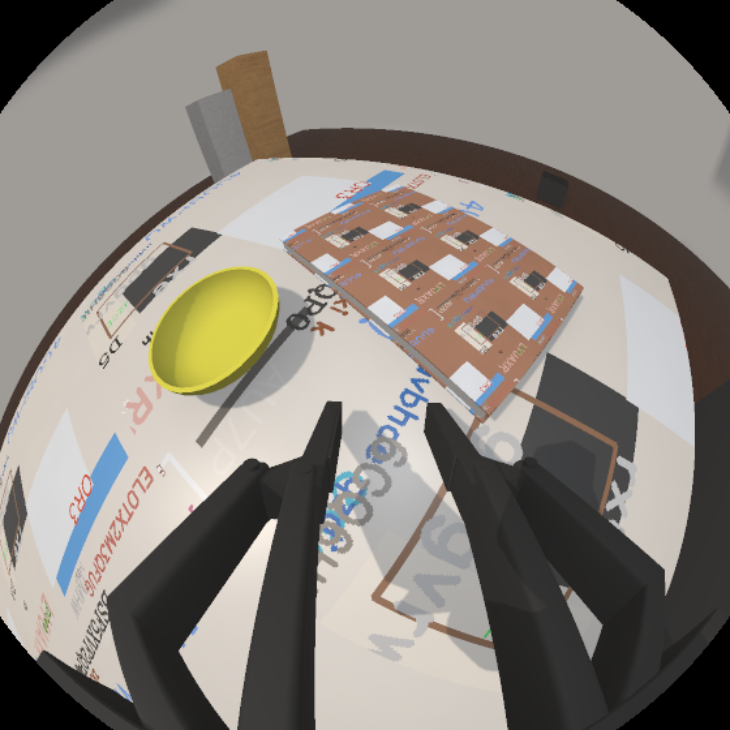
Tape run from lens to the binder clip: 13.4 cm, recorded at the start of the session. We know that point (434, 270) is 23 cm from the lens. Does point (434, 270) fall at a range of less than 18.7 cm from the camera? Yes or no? No
